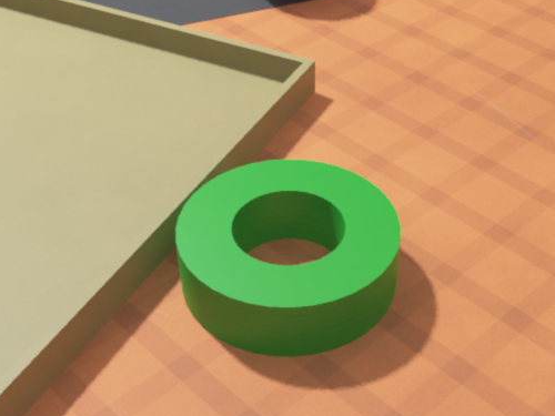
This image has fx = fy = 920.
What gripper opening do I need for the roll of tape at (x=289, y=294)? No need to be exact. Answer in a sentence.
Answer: In reality, the roll of tape at (x=289, y=294) is 0.06 metres wide.
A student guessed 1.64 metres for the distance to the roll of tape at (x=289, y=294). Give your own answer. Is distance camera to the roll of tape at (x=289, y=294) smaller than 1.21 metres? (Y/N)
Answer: Y
